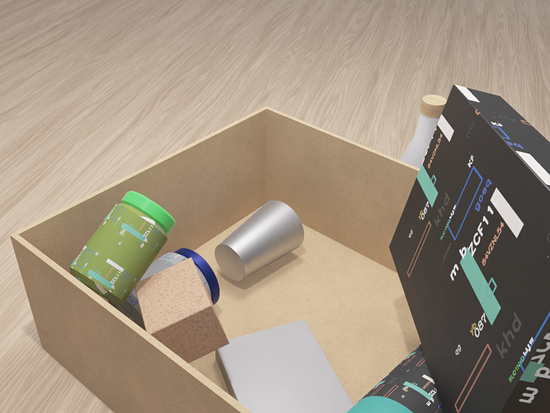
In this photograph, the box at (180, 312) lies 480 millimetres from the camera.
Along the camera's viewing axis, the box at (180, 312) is 480 millimetres out.
